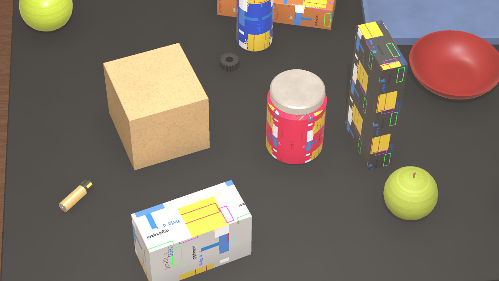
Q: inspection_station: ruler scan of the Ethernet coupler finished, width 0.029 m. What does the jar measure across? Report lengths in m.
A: 0.08
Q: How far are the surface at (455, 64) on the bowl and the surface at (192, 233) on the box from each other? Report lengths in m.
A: 0.53
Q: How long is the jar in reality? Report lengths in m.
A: 0.13
